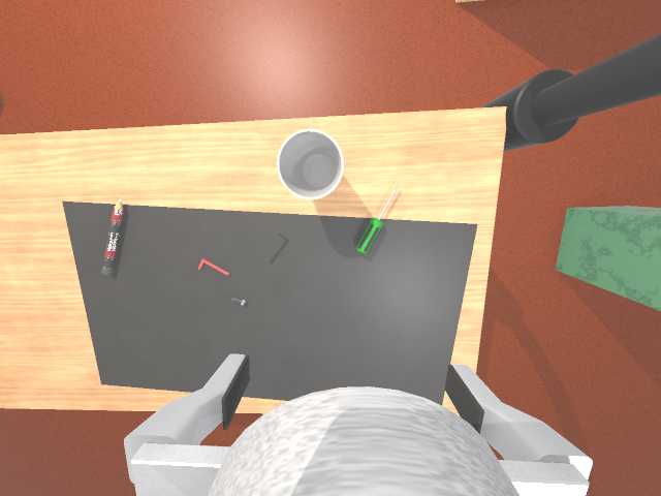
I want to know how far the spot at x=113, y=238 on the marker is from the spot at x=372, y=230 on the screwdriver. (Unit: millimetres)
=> 434 mm
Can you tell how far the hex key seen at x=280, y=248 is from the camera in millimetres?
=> 413 mm
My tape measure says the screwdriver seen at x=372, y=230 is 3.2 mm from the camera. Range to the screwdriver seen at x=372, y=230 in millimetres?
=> That 3.2 mm doesn't fit this picture. I'd estimate 379 mm.
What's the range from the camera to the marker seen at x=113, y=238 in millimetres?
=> 415 mm
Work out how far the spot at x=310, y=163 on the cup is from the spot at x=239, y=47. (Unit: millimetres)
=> 1128 mm
